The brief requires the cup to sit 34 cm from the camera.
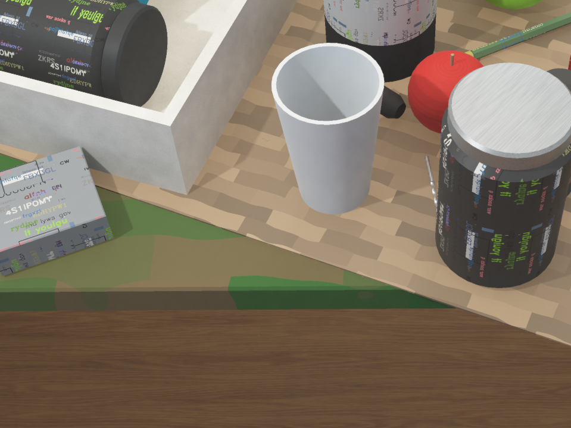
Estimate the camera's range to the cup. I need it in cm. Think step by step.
Actual size ≈ 6.5 cm
Endpoints: (286, 140), (379, 114)
Apparent size = √((379 - 286)² + (140 - 114)²) = 97 px
Focal length ≈ 1080 px
Depth = focal length · actual size / apparent size = 1080 · 6.5 / 97 = 72.4 cm
